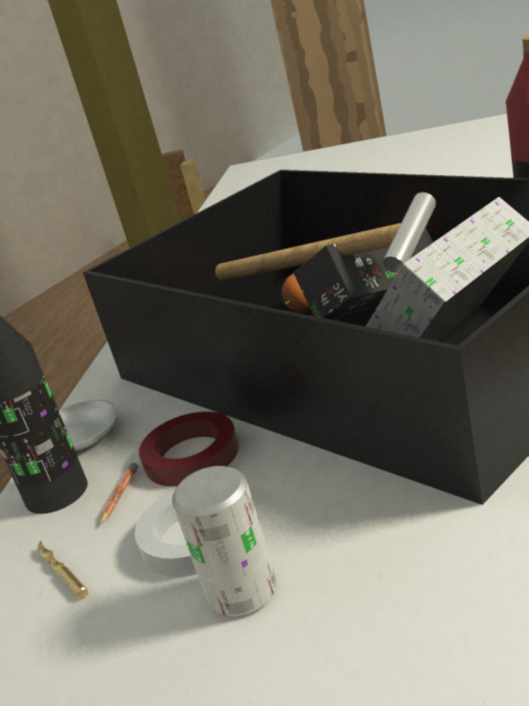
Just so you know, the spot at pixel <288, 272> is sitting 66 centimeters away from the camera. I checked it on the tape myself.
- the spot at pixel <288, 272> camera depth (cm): 66
